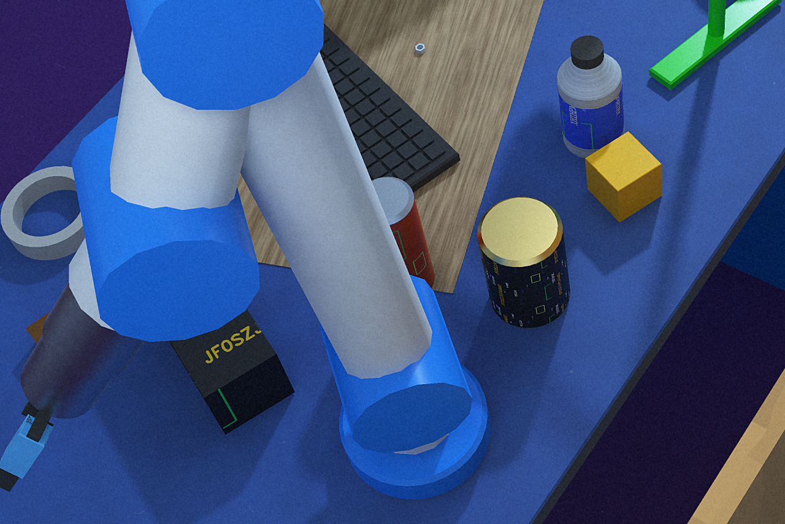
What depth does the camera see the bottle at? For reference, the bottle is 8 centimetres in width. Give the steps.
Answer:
True size = 8.0 cm (given)
Endpoints: (558, 99), (622, 93)
Size in pixels = sqrt((622 - 558)^2 + (99 - 93)^2) = 64 px
Focal length ≈ 1380 px
Depth = focal length * true size / size in pixels = 1380 * 8.0 / 64 = 172.5 cm
